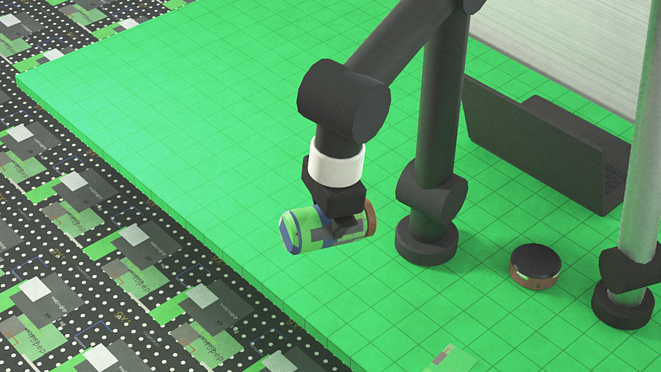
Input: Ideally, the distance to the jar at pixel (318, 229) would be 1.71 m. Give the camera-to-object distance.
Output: ~1.4 m
